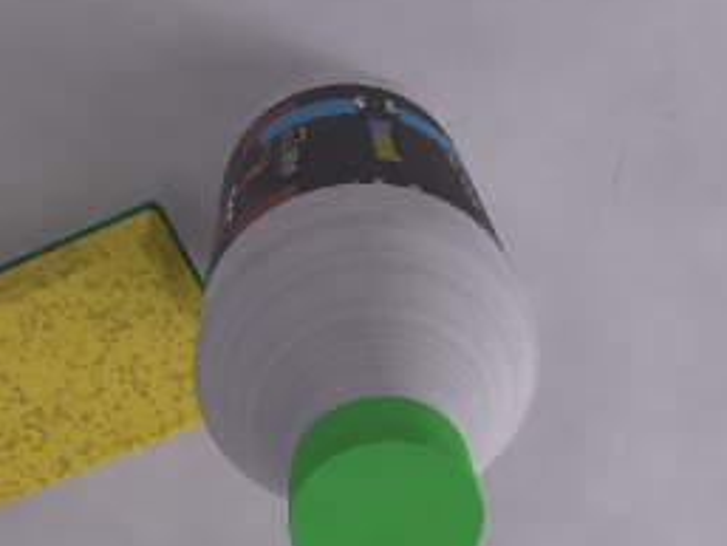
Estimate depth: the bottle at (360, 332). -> About 17.8 centimetres
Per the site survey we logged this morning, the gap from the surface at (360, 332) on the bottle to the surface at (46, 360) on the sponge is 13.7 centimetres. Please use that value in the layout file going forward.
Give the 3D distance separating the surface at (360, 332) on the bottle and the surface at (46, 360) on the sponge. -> 13.7 centimetres
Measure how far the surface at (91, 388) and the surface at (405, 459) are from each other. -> About 15.4 centimetres
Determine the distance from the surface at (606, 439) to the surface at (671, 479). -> About 2.9 centimetres
